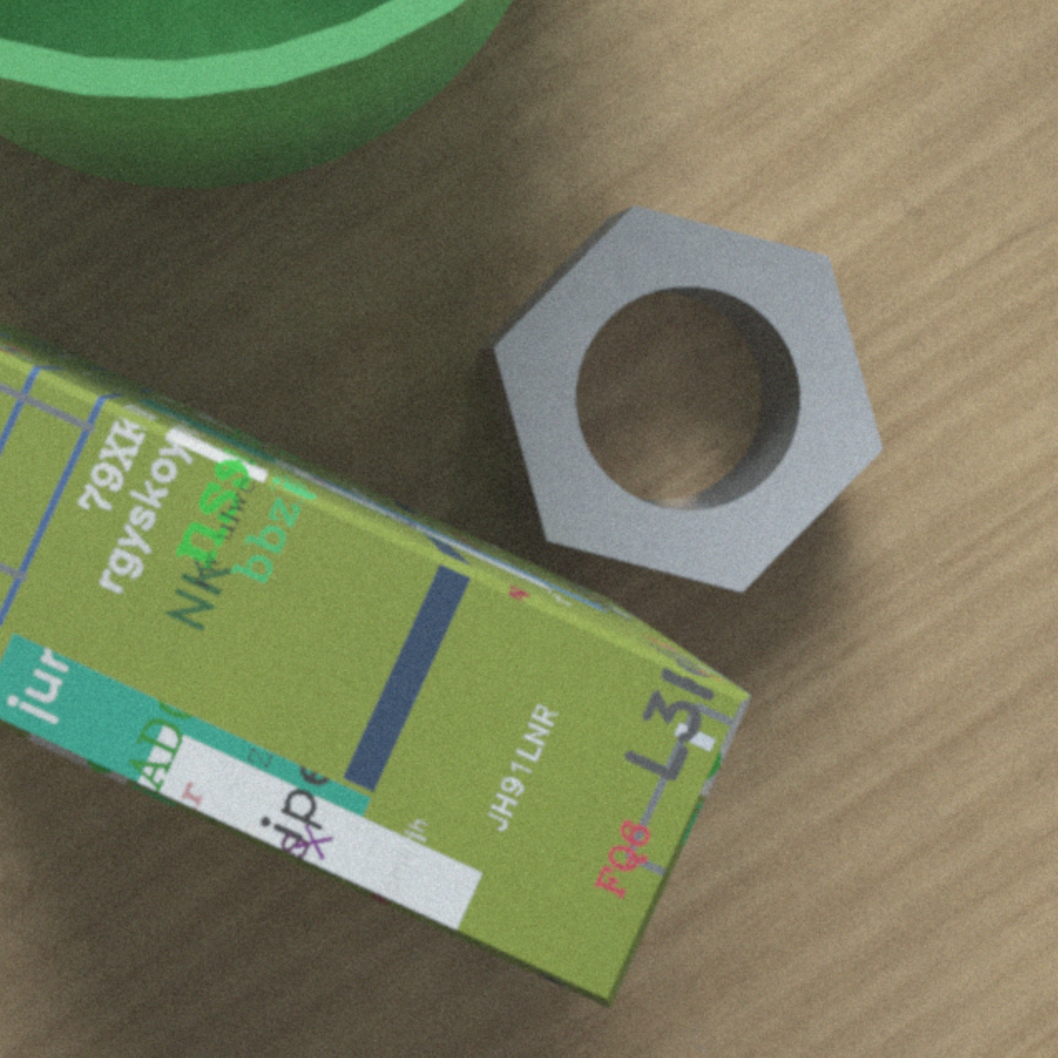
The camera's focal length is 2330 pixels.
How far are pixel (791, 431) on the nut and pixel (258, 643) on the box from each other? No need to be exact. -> 9 centimetres
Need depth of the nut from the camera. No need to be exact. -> 26 centimetres
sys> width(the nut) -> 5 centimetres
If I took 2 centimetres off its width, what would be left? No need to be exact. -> 3 centimetres
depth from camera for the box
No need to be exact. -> 21 centimetres
